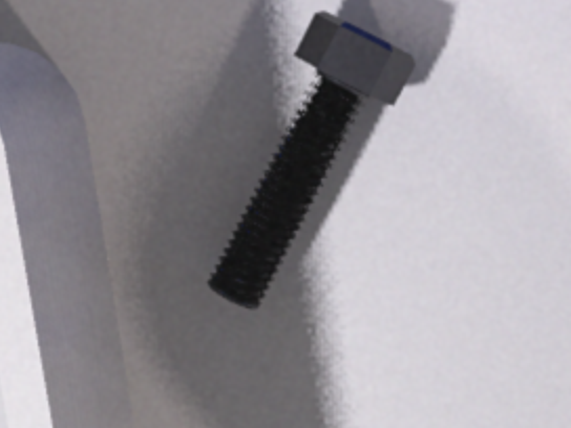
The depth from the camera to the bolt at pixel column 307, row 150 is 23.9 centimeters.
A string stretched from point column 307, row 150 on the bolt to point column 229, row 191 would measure 2.4 centimeters.
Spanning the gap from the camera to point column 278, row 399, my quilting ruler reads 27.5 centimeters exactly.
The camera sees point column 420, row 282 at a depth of 27 centimeters.
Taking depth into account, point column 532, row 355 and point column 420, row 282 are 2.9 centimeters apart.
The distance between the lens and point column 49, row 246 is 22.5 centimeters.
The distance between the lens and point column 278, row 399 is 27.5 centimeters.
